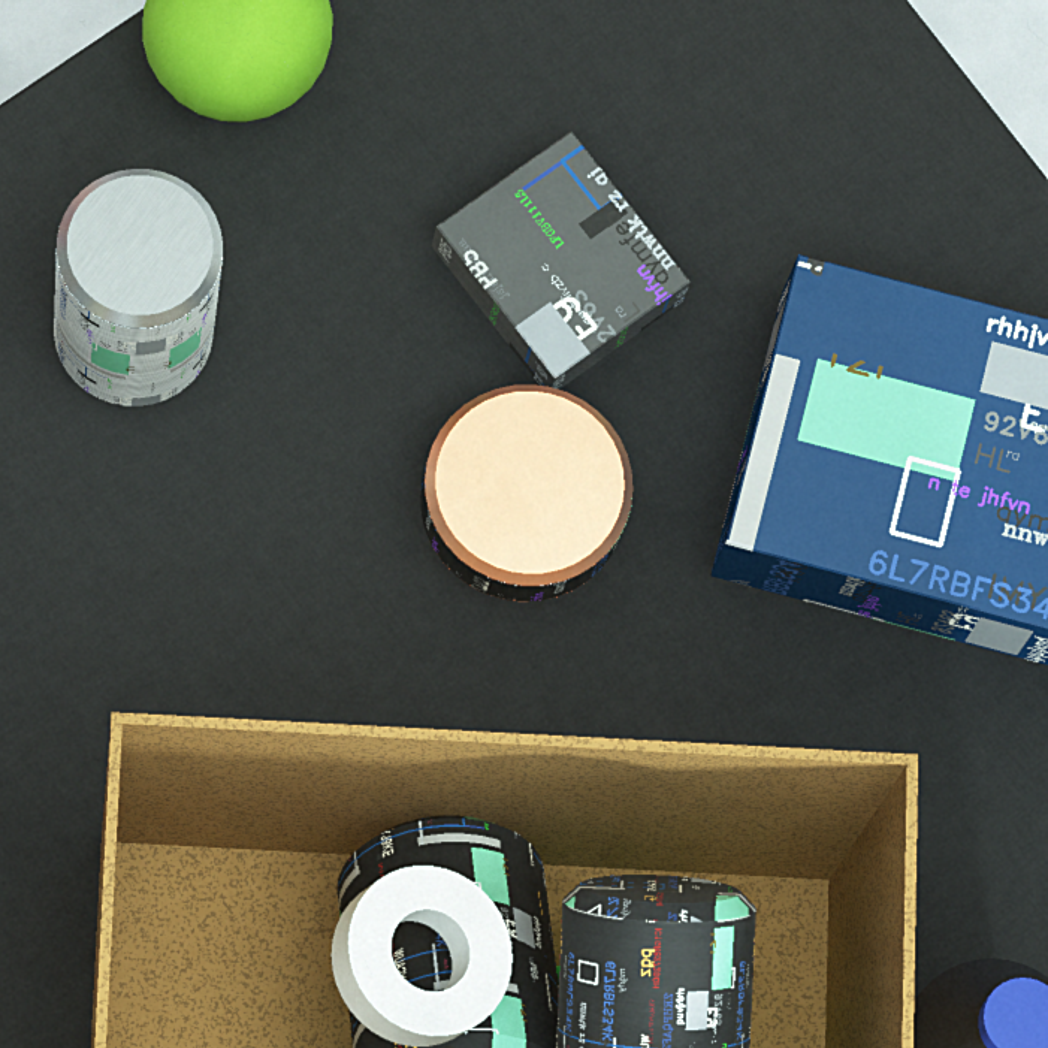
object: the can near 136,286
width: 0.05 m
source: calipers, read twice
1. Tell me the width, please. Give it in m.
0.05
